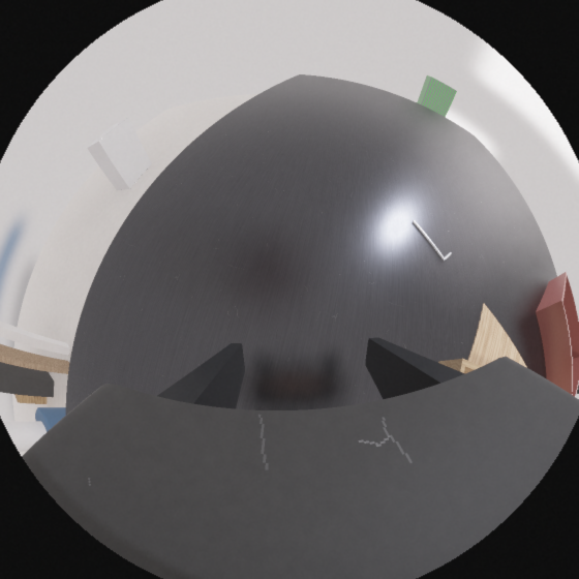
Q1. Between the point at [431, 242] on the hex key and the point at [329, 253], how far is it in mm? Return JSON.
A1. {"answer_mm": 133}

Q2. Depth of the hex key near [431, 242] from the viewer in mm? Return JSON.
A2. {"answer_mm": 186}

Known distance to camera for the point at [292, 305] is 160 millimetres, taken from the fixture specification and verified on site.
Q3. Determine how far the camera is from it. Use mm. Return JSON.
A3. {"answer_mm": 160}

